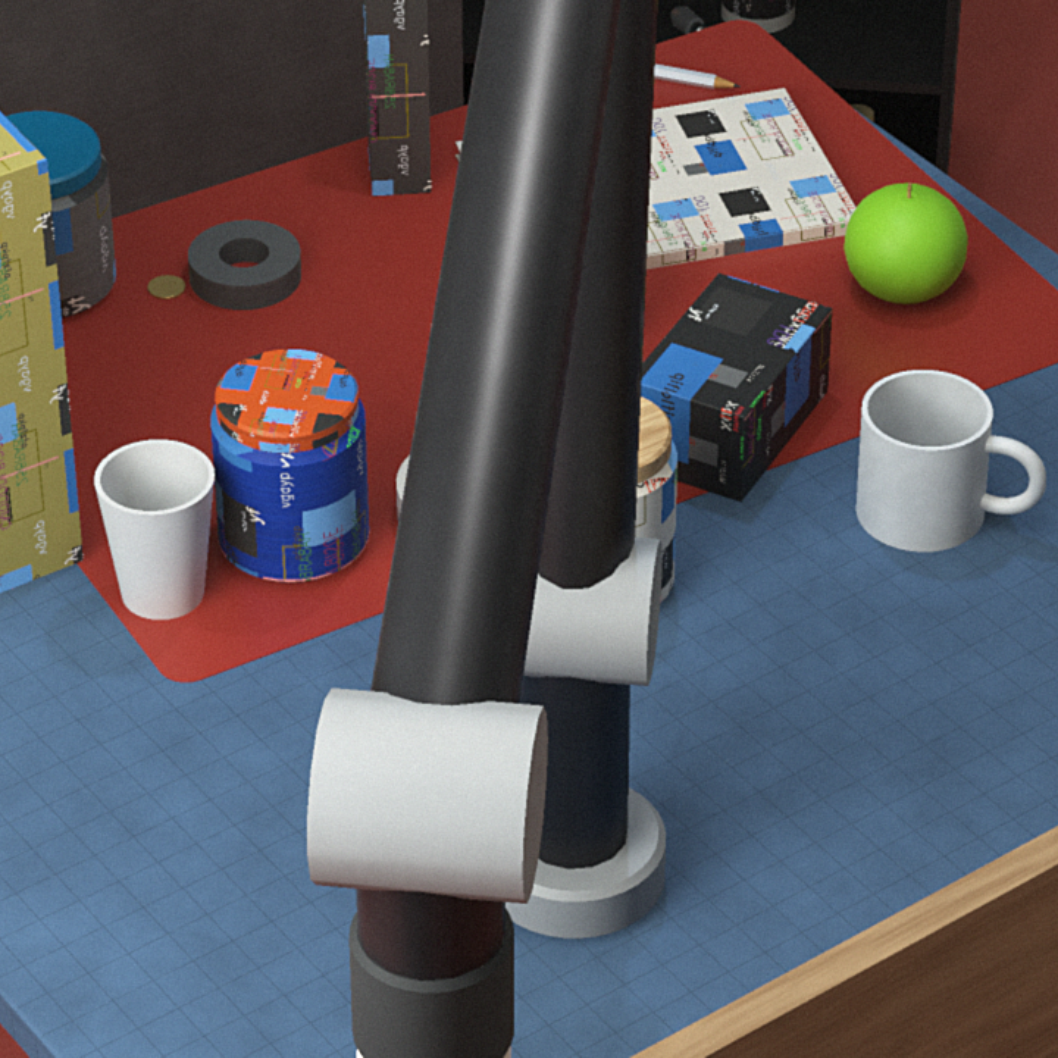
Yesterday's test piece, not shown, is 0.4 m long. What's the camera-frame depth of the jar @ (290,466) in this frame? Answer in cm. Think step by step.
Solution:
True size ~ 13.5 cm
Opposite edges: (285, 350), (294, 582)
Apparent size = sqrt((294 - 285)**2 + (582 - 350)**2) = 232 px
Focal length ~ 4280 px
Depth = focal length * true size / apparent size = 4280 * 13.5 / 232 = 249.1 cm
